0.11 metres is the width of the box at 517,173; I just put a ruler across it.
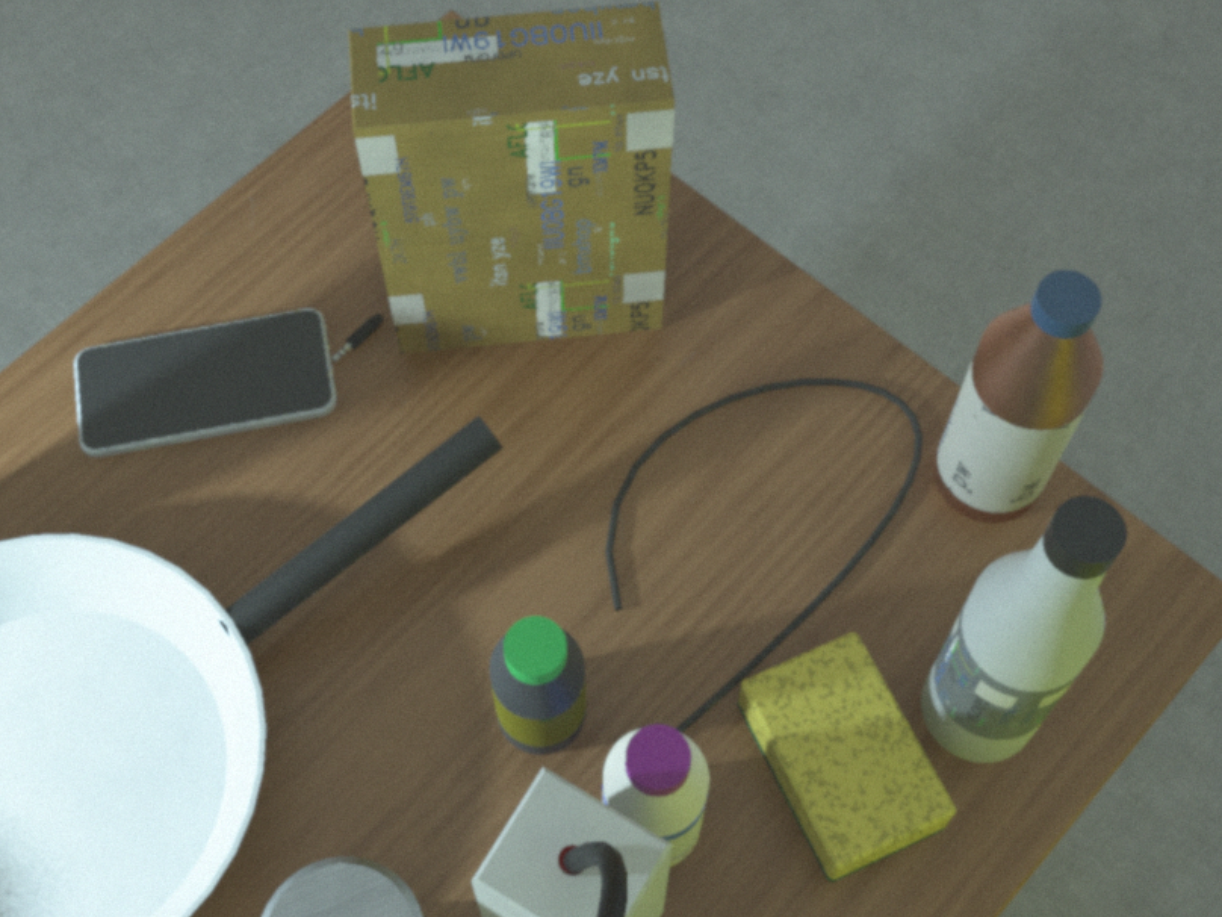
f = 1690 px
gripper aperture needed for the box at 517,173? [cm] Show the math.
True size ≈ 11.0 cm (your figure)
Answer: 11.0 cm
